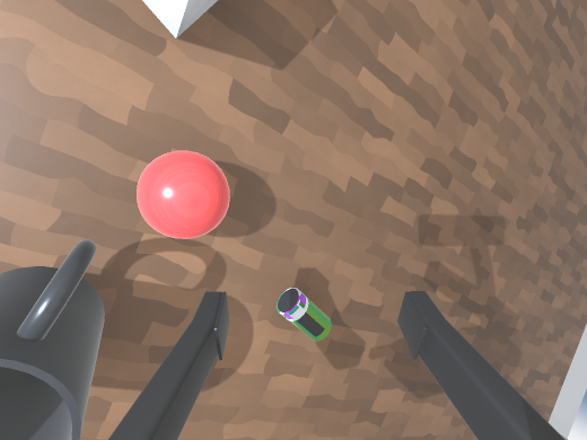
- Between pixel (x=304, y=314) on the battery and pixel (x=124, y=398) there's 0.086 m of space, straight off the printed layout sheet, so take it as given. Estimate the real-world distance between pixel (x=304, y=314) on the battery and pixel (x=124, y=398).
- 0.086 m
